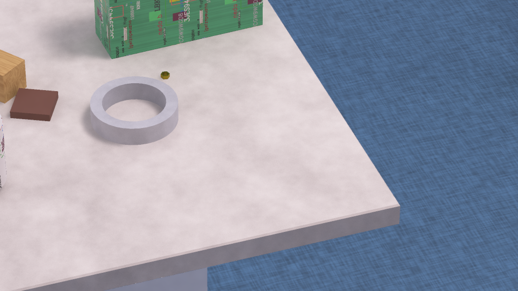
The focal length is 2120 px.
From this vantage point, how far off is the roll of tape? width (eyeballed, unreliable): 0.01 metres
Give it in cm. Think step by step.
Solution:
Actual span: about 10.3 cm
Opposite edges: (90, 110), (178, 110)
Apparent span = 178 - 90 = 88 px
Depth = focal length * actual span / apparent span = 2120 * 10.3 / 88 = 248.1 cm
